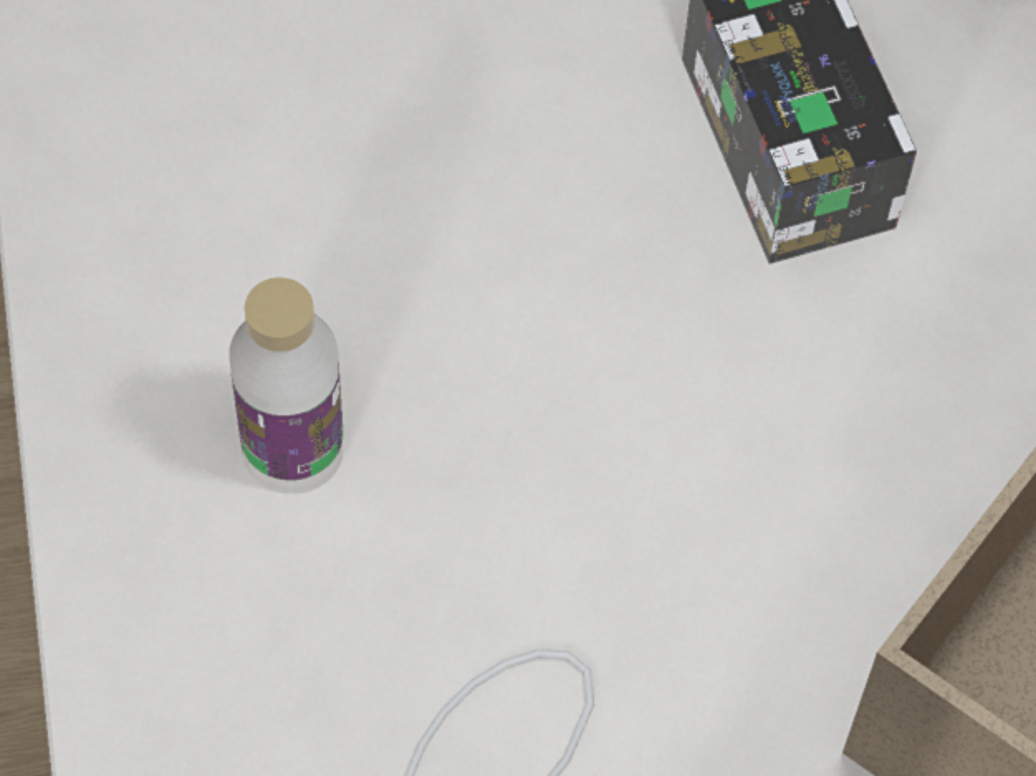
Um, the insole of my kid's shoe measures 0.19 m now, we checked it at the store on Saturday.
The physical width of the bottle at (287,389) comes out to 0.05 m.
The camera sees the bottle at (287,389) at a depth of 1.3 m.
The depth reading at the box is 1.41 m.
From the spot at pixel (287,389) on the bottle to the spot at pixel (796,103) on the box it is 0.29 m.
